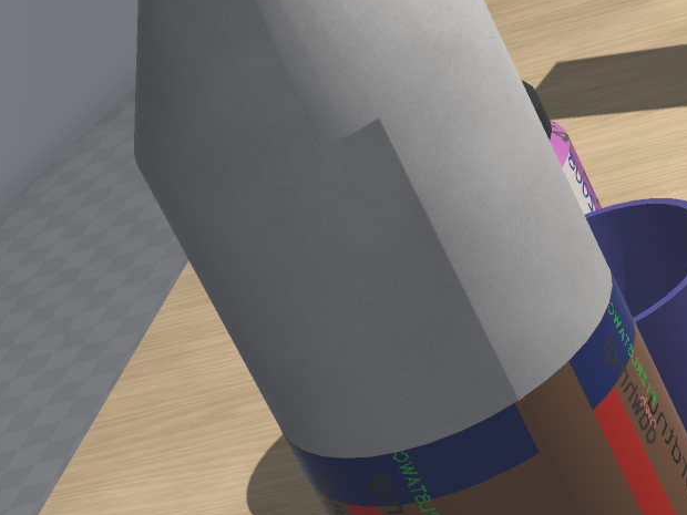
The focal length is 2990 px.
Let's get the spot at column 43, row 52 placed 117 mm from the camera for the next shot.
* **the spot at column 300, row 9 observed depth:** 650 mm
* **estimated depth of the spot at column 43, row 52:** 3662 mm
